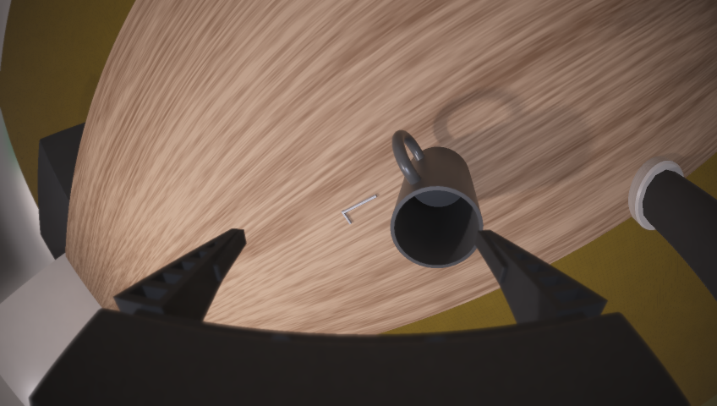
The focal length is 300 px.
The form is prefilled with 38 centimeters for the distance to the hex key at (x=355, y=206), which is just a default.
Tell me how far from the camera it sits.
Somewhere near 34.5 centimeters.
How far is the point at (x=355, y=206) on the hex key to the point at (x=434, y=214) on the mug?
Around 9.2 centimeters.
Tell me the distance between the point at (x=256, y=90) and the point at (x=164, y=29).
19.1 centimeters or so.
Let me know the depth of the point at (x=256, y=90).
That's 31.6 centimeters.
